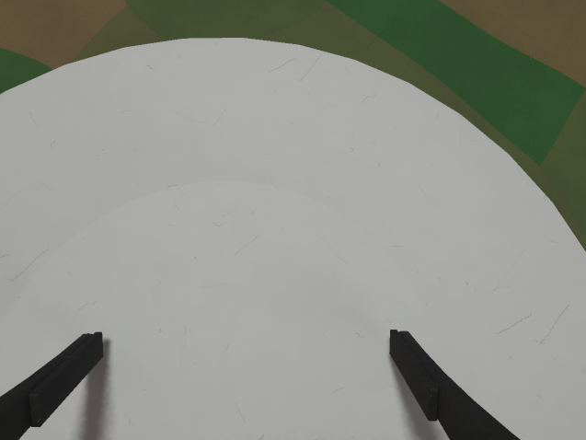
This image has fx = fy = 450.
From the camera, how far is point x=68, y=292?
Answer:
approx. 159 mm
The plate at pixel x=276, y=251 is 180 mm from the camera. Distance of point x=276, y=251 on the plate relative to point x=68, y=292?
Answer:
approx. 80 mm
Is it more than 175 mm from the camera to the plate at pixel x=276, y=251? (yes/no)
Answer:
yes
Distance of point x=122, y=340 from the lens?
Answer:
approx. 165 mm
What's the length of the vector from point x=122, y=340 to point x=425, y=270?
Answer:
approx. 117 mm
